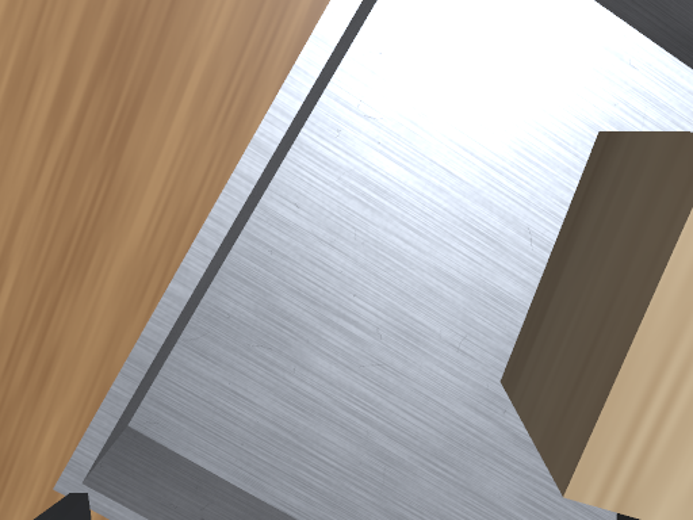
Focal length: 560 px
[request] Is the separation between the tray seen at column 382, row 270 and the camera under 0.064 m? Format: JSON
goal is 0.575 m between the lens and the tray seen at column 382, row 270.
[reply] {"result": false}
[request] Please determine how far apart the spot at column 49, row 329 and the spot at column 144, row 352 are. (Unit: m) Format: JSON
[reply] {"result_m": 0.035}
